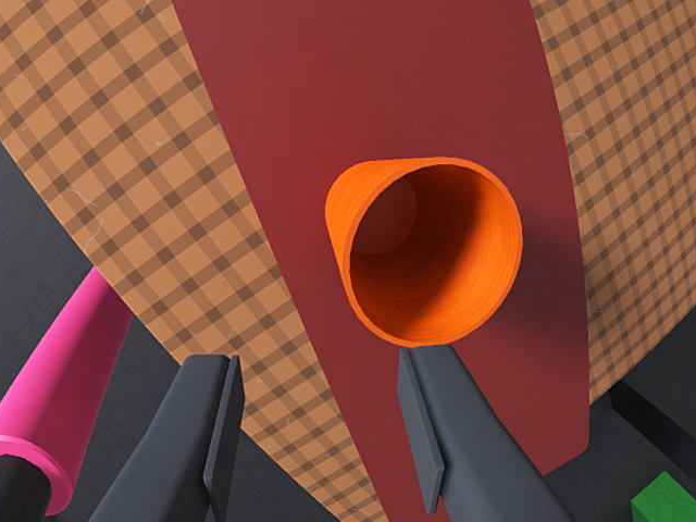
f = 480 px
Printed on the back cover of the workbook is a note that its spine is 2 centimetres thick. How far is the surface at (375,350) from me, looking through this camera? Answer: 33.9 centimetres
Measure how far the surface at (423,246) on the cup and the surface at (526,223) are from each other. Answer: 9.9 centimetres
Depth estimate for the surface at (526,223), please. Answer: 33.9 centimetres
